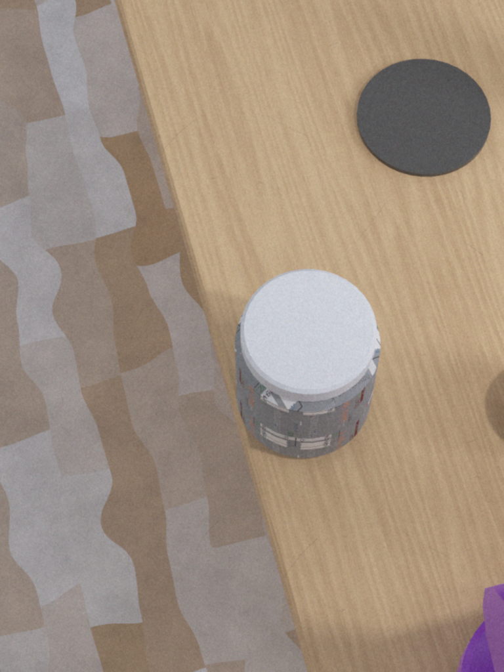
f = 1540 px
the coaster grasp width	8.6 centimeters.
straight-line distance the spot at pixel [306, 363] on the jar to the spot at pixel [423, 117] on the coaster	24.9 centimeters.
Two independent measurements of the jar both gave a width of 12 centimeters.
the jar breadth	12 centimeters.
